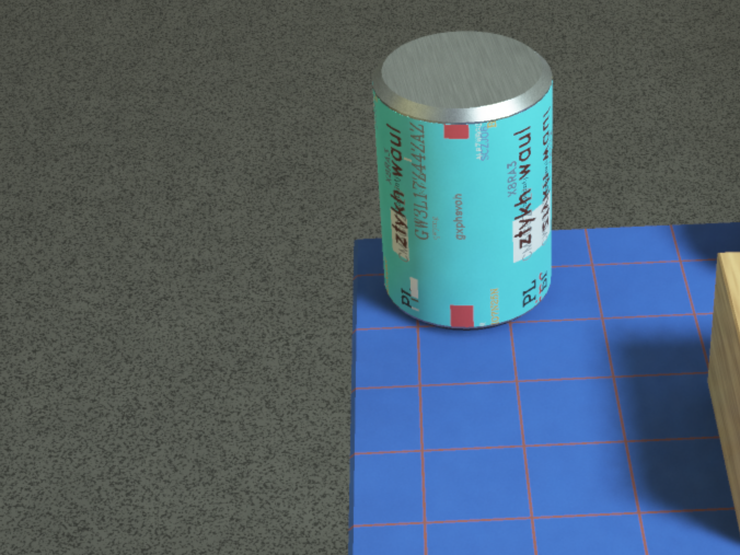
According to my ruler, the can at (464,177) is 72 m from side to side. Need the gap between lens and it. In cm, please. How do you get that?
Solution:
72 m can't be right, so I'll go by the picture.
Actual size ≈ 7.2 cm
Endpoints: (379, 180), (551, 180)
Apparent size = 551 − 379 = 172 px
Focal length ≈ 1650 px
Depth = focal length × actual size ÷ apparent size = 1650 × 7.2 ÷ 172 = 69.1 cm
